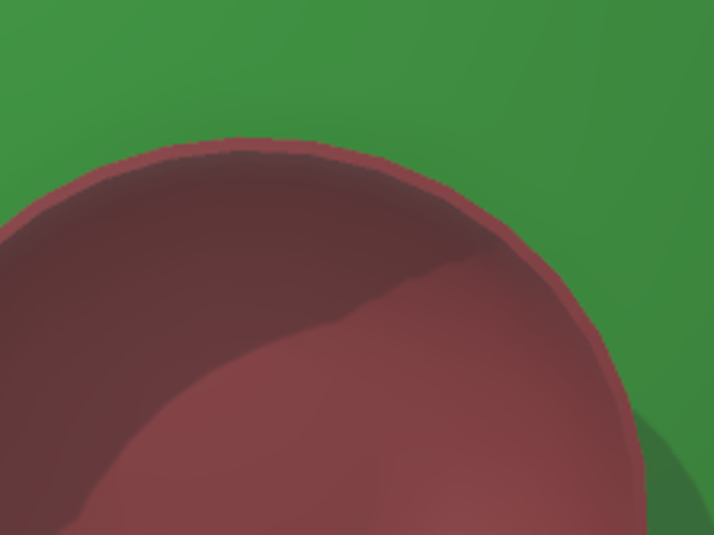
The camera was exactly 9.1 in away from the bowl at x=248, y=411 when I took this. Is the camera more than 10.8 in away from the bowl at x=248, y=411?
No
